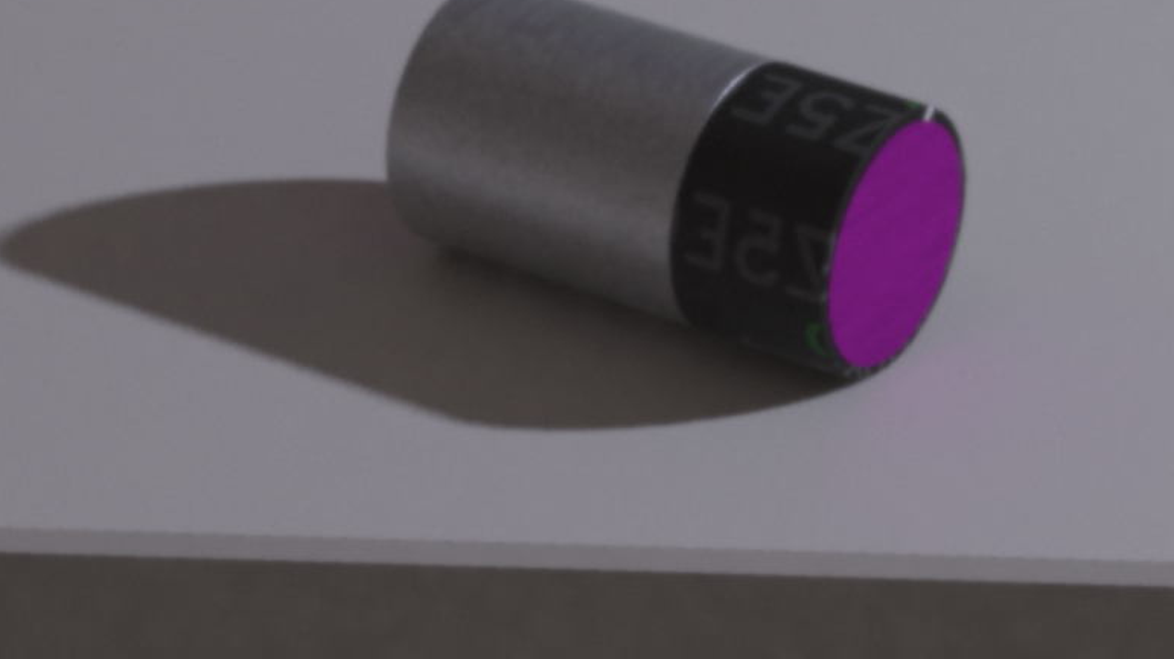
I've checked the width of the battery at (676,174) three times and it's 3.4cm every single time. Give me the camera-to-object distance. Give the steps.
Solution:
Actual size ≈ 3.4 cm (your figure)
Edges: (631, 305), (718, 41)
Apparent size = √((718 - 631)² + (305 - 41)²) = 278 px
Focal length ≈ 6360 px
Distance from the camera = focal length · actual size / apparent size = 6360 · 3.4 / 278 = 77.8 cm
